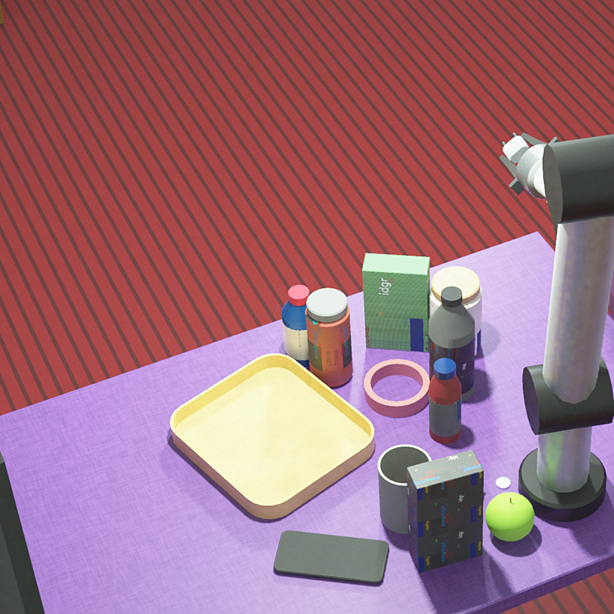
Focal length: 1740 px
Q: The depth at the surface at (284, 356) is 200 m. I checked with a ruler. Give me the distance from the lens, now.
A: It looks closer to 2.54 m, so I'd double-check that 200 m.
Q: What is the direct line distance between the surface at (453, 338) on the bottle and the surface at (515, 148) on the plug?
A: about 0.28 m
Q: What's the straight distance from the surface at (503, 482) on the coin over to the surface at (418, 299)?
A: about 0.3 m
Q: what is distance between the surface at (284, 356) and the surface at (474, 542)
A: about 0.44 m
